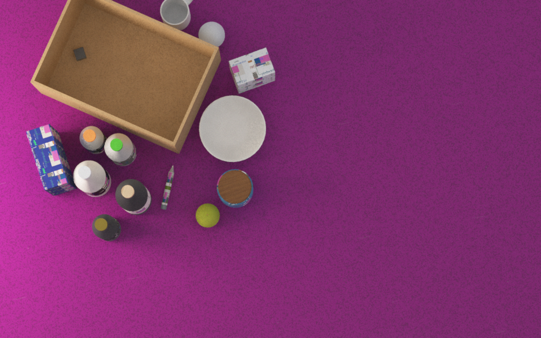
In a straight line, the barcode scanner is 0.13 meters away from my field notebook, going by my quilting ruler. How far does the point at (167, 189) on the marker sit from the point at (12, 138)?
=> 0.4 meters
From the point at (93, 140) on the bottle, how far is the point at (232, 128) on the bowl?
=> 0.4 meters
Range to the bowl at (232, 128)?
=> 4.8 meters
